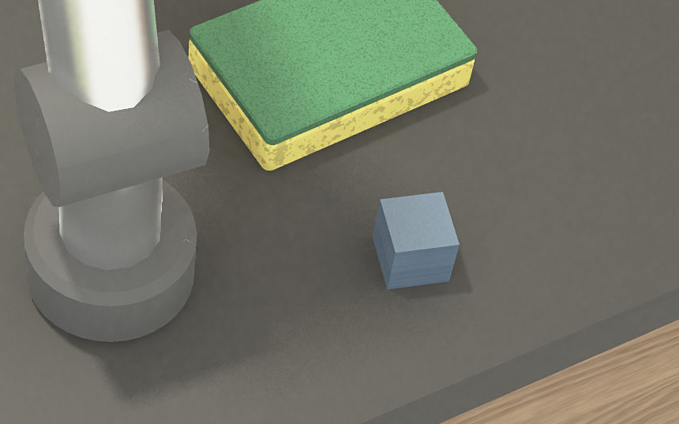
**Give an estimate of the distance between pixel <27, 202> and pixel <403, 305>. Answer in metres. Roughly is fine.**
0.17

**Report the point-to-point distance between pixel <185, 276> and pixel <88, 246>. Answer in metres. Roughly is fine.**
0.04

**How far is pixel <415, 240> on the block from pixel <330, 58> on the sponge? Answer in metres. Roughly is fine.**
0.11

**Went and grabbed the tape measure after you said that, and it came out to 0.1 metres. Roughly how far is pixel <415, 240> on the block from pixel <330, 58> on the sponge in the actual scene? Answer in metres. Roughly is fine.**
0.1

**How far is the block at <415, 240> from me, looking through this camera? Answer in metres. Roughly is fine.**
0.71

